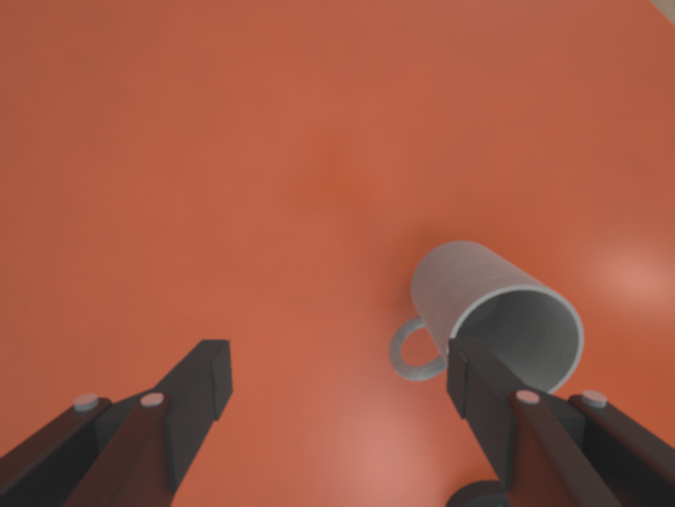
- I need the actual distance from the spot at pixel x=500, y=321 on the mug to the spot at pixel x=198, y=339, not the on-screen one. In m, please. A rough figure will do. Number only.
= 0.27
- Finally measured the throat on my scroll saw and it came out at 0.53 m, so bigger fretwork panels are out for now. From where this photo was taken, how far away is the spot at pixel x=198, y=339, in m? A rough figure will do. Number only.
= 0.35
